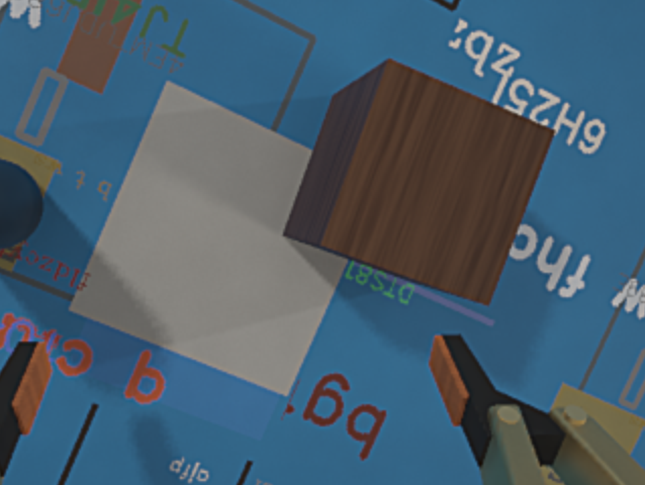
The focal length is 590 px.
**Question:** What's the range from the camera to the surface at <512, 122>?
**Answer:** approx. 17 centimeters

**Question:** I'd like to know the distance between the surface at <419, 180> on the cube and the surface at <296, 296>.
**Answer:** approx. 6.9 centimeters

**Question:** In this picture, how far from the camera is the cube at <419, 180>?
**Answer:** approx. 16.4 centimeters

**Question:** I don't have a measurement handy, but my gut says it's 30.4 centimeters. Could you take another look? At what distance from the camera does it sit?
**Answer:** approx. 16.4 centimeters

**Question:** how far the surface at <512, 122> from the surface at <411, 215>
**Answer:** approx. 3.8 centimeters

